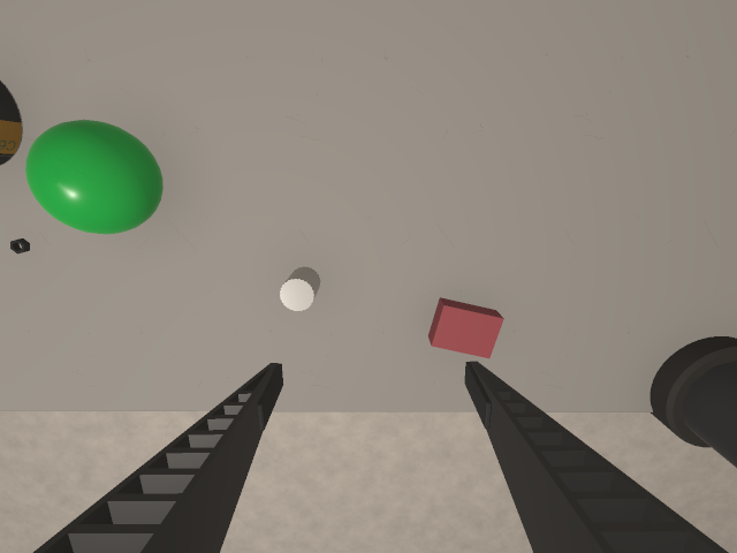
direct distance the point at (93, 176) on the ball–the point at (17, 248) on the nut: 136 mm
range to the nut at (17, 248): 266 mm
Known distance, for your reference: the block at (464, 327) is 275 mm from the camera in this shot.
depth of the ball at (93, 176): 201 mm
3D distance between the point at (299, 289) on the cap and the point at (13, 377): 273 mm
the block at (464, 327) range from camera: 275 mm
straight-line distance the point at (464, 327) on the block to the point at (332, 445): 1166 mm
